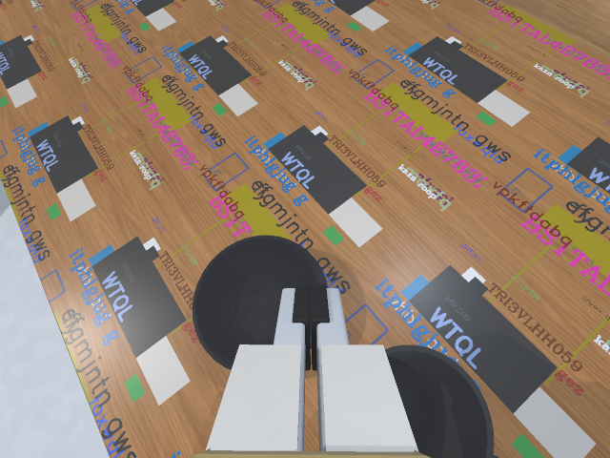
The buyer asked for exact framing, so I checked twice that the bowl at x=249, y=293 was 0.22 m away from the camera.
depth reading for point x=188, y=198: 0.26 m
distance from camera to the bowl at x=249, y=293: 0.22 m
